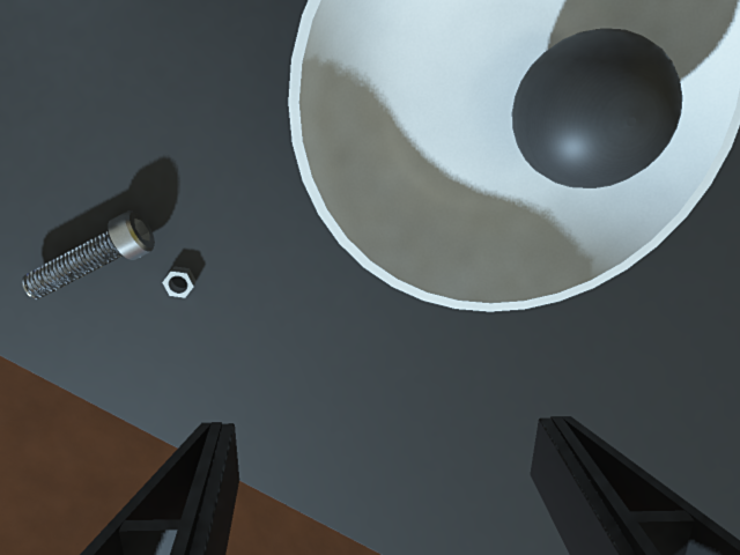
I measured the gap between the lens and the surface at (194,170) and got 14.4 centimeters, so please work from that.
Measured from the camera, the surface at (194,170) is 14.4 centimeters away.
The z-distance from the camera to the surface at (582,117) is 11.2 centimeters.
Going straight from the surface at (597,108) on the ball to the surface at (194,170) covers 9.5 centimeters.
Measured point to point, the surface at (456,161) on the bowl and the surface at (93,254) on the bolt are 9.7 centimeters apart.
